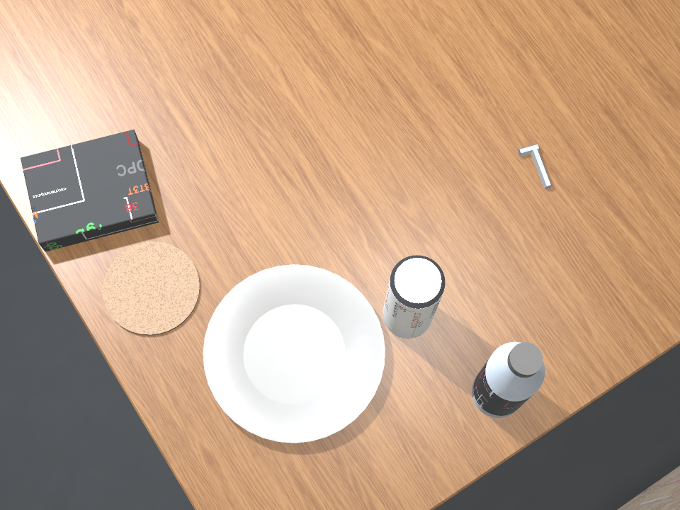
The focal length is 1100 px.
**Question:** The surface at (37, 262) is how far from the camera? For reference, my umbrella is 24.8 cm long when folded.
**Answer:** 216.5 cm.

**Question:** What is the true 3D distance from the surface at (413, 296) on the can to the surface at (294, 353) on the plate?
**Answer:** 17.6 cm.

